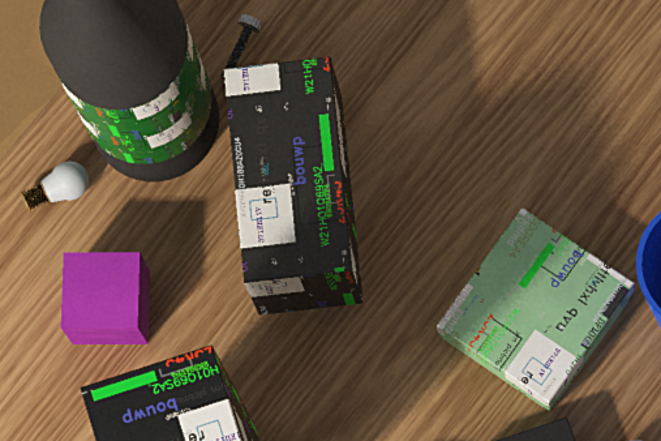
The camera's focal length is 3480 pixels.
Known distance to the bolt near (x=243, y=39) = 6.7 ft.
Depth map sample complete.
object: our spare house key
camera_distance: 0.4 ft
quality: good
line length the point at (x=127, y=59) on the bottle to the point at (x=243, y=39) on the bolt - 0.7 ft
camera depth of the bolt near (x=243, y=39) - 6.7 ft
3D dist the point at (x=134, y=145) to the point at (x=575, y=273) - 0.8 ft
